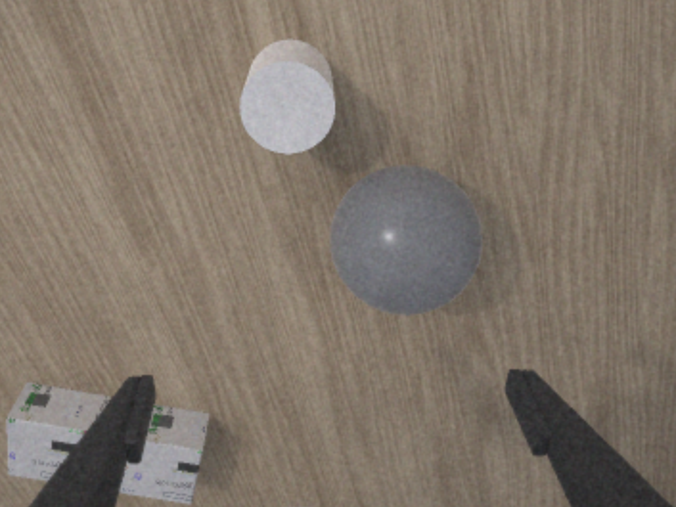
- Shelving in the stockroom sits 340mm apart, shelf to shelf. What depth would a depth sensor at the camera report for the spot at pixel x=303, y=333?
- 292mm
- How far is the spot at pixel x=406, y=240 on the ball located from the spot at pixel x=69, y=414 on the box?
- 197mm
